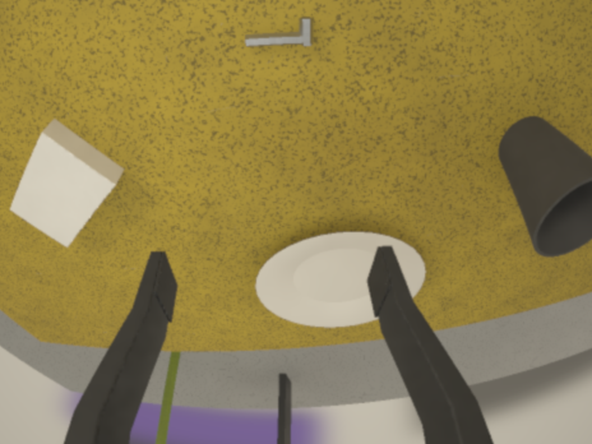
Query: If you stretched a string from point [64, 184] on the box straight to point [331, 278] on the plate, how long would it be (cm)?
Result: 27.5 centimetres
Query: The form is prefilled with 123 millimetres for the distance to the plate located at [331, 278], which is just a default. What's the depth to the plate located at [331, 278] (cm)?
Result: 37.1 centimetres
